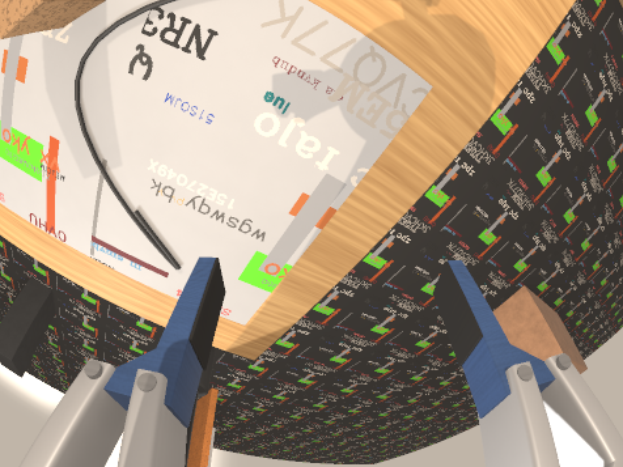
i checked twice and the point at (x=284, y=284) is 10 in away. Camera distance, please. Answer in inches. 10 in
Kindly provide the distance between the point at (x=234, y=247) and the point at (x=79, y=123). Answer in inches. 6 in
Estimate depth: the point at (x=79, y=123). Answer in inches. 6.2 in
